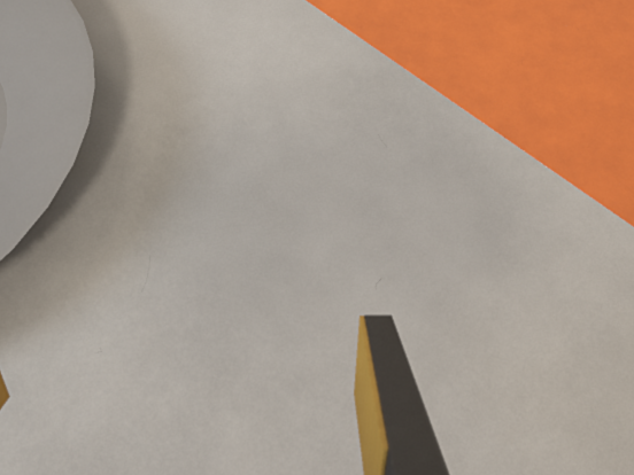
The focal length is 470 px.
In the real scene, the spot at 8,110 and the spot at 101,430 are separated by 0.14 meters, point to point.
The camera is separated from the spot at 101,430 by 0.16 meters.
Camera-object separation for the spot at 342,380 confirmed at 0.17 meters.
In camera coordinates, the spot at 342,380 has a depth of 0.17 meters.
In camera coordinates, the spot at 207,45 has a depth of 0.23 meters.
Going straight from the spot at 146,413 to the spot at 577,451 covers 0.15 meters.
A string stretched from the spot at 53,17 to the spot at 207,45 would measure 0.07 meters.
